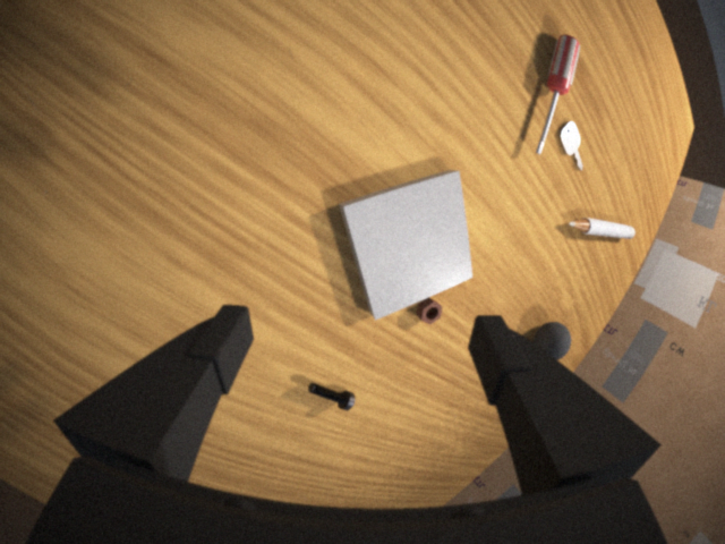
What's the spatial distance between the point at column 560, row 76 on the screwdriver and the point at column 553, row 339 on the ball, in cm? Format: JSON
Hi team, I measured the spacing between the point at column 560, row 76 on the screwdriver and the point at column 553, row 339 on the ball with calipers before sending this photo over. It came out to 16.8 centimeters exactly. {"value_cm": 16.8}
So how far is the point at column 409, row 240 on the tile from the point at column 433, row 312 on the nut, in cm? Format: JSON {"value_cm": 4.7}
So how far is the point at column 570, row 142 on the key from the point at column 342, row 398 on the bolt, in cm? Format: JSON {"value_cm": 20.5}
